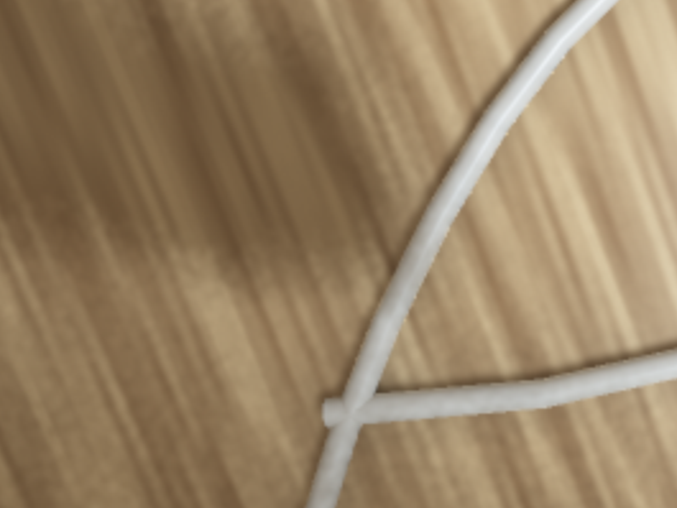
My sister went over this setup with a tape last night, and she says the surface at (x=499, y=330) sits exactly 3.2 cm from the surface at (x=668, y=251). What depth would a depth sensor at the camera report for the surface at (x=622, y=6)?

19.2 cm.

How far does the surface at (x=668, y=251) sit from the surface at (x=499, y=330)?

From what you told me, 3.2 cm.

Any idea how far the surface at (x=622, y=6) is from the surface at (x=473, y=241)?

I get 4.7 cm.

